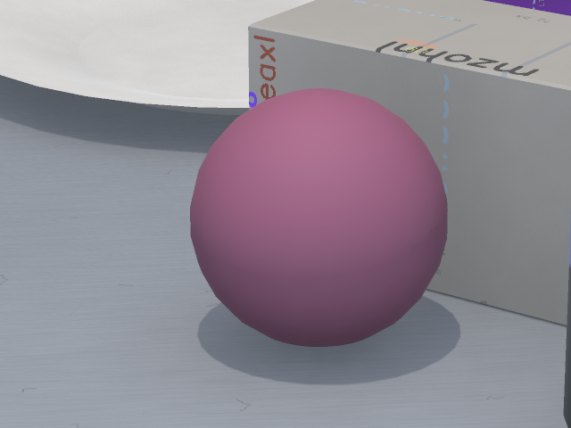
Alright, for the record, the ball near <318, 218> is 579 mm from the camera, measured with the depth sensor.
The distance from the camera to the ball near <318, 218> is 579 mm.
